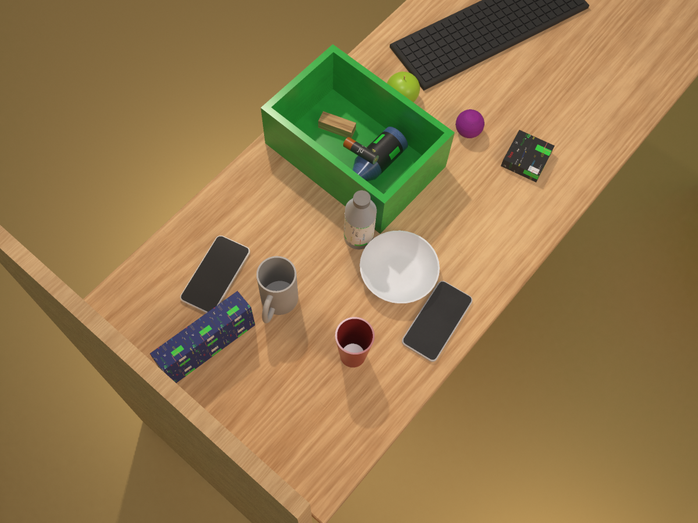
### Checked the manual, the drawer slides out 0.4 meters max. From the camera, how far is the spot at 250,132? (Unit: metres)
2.52 meters

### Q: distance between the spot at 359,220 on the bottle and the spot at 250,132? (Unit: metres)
1.22 meters

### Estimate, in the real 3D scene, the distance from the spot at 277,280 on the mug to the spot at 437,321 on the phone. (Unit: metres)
0.3 meters

